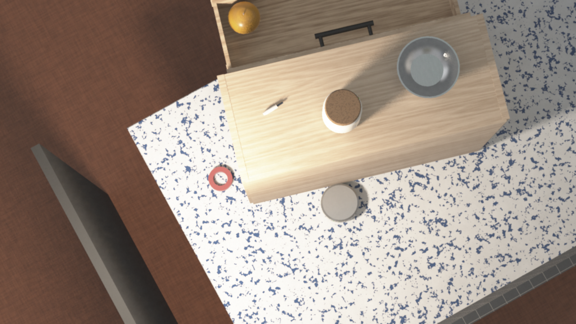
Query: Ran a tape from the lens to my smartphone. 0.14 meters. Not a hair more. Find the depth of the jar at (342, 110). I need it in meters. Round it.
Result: 2.7
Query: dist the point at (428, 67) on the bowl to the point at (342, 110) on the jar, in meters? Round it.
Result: 0.2
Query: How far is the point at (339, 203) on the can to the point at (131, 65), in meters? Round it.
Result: 1.1
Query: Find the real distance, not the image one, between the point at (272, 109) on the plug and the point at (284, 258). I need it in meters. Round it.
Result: 0.5
